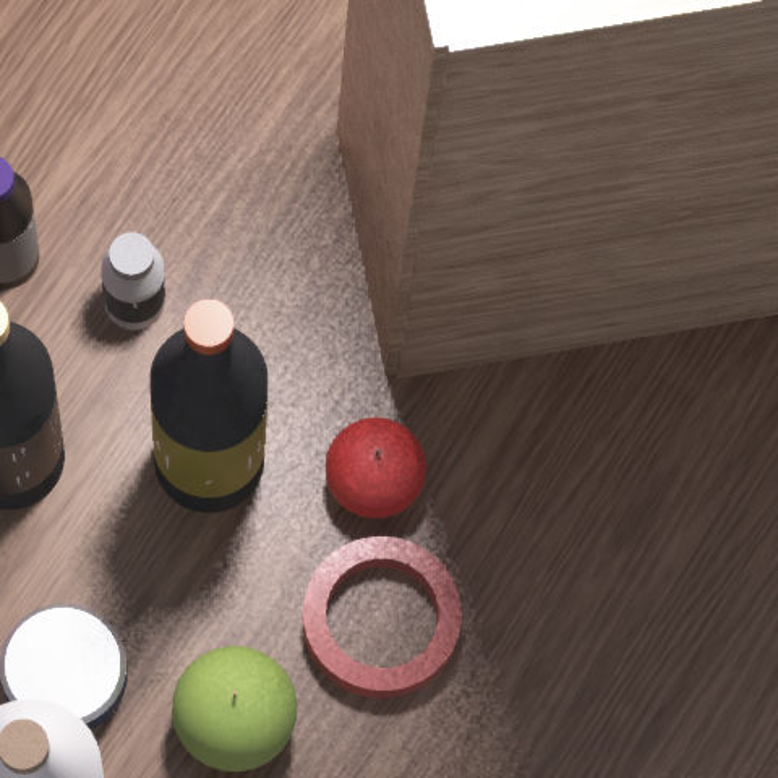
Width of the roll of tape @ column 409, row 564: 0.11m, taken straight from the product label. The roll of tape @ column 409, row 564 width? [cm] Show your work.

Physical size ≈ 11.0 cm, as given
There's nothing to calculate: the width is 11.0 cm.
